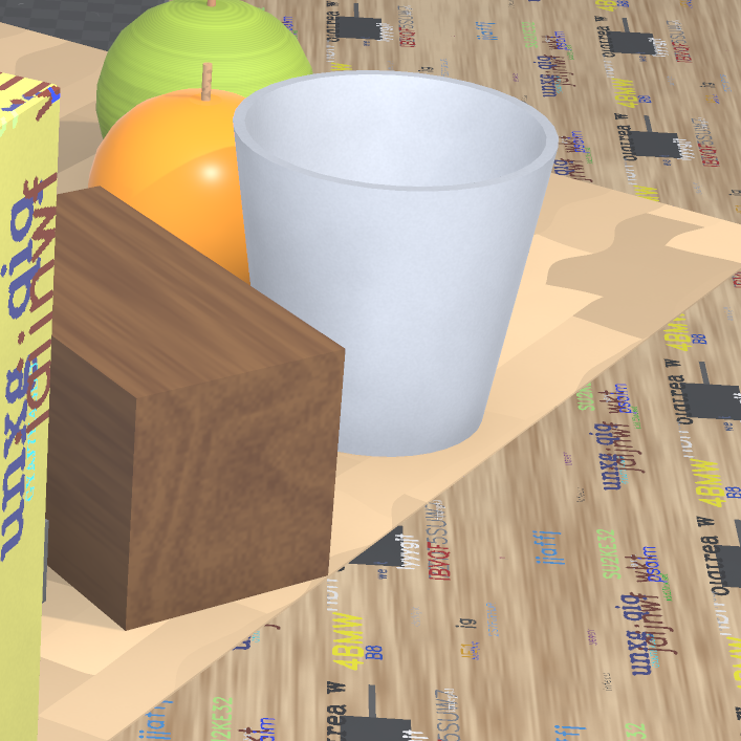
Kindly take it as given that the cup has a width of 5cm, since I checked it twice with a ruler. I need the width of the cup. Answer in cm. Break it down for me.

Physical span = 5.0 cm (from the question)
So the width is 5.0 cm.
